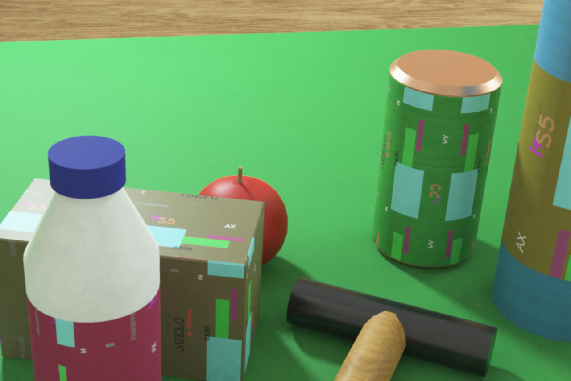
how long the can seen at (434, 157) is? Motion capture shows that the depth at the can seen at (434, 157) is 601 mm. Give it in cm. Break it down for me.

Depth = 60.1 cm (given)
Opposite edges: (415, 267), (449, 50)
Size in the image = √((449 − 415)² + (267 − 50)²) = 220 px
Focal length ≈ 990 px
Actual size = depth × size in the image / focal length = 60.1 × 220 / 990 = 13.4 cm
